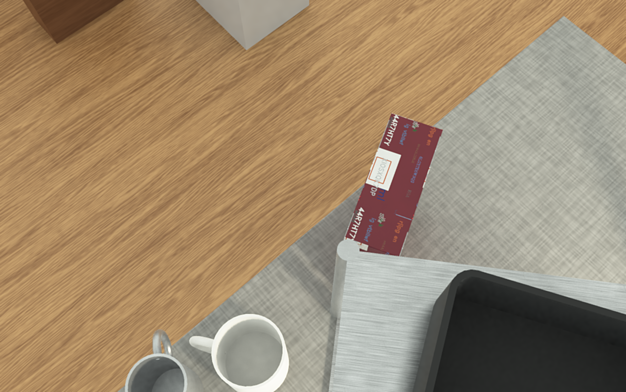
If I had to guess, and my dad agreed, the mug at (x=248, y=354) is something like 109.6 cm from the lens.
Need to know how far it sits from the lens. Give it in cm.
80.5 cm
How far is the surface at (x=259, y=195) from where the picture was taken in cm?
177.4 cm
